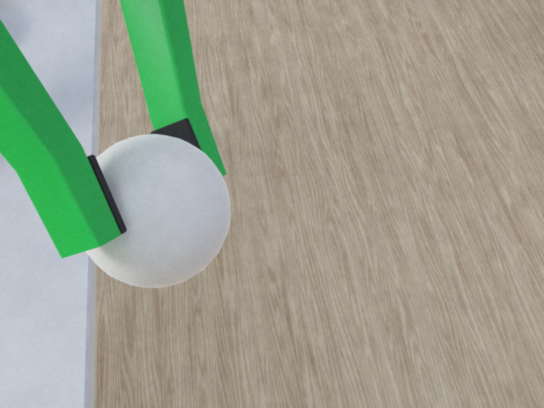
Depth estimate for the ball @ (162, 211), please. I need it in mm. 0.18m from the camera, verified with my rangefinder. 180 millimetres
